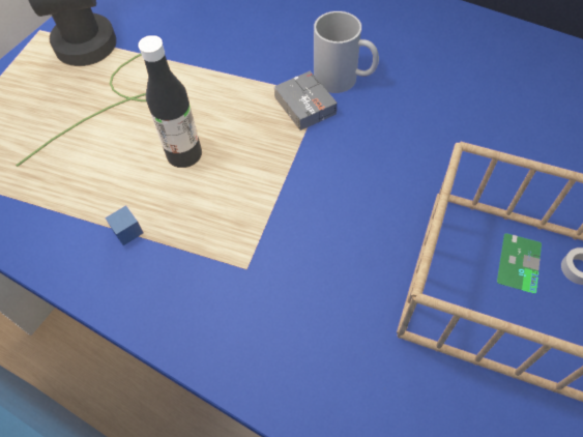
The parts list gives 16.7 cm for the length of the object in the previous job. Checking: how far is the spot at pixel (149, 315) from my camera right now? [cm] 76.8 cm.
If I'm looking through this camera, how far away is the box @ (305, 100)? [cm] 92.9 cm.
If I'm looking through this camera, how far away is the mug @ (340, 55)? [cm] 90.5 cm.
